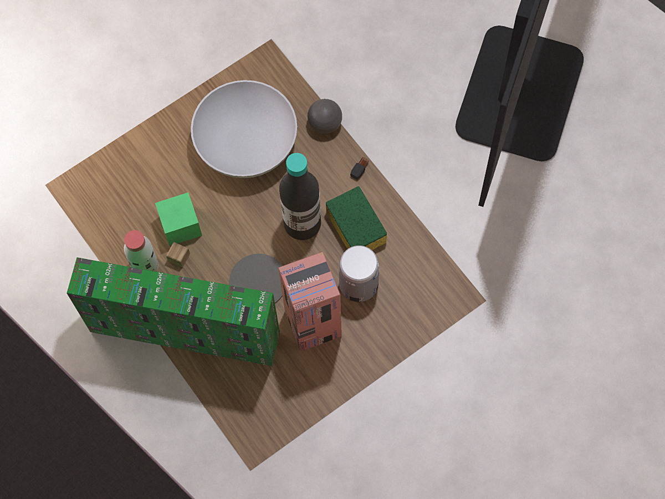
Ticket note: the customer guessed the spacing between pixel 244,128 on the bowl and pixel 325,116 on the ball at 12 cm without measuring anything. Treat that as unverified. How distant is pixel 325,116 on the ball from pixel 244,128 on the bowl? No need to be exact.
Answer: 14 cm
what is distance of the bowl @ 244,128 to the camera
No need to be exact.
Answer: 222 cm
